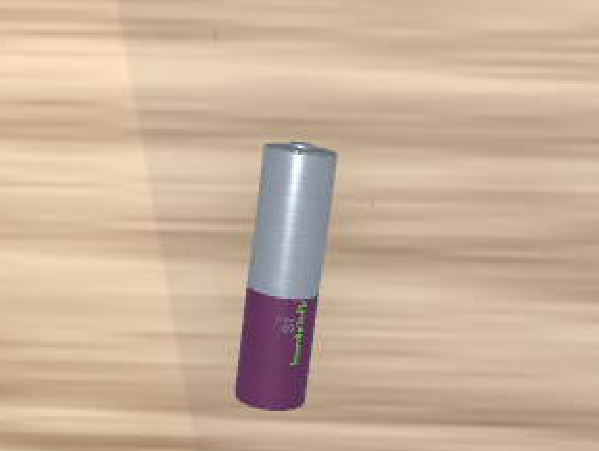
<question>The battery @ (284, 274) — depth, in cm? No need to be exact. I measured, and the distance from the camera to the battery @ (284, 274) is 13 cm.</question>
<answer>13</answer>
